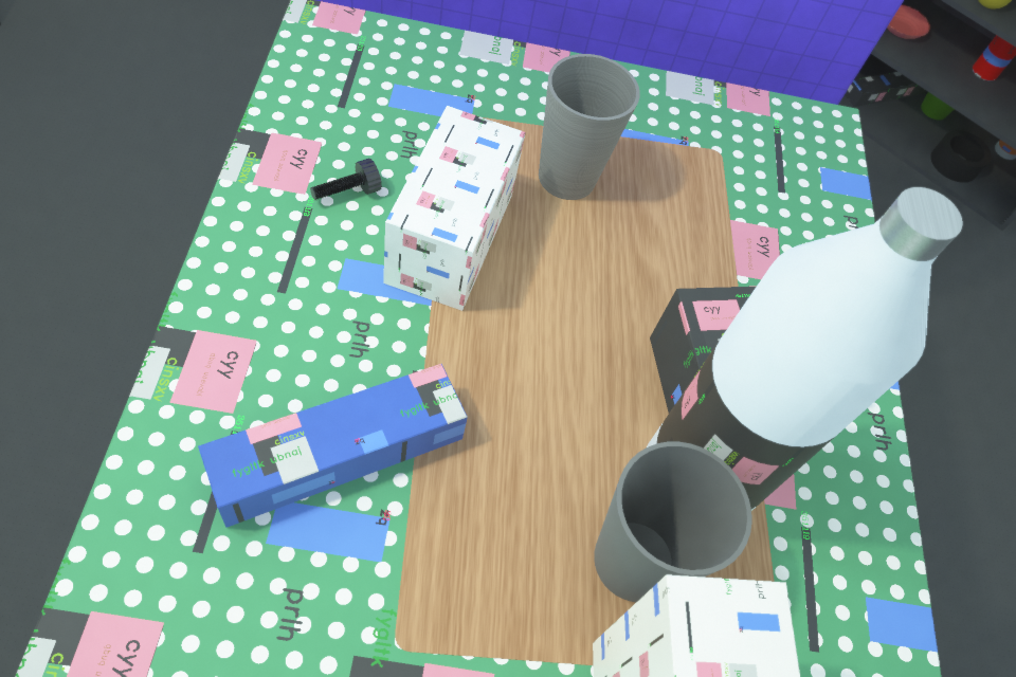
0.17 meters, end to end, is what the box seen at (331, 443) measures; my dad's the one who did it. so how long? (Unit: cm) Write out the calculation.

Physical span ≈ 17.0 cm (as stated)
There's nothing to calculate: the length is 17.0 cm.
